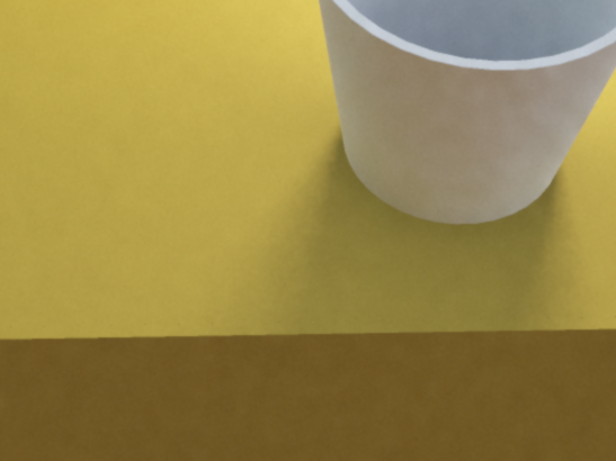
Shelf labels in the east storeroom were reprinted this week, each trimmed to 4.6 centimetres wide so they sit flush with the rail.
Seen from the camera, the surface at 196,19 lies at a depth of 50.9 centimetres.
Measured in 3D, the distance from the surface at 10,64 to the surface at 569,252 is 17.8 centimetres.
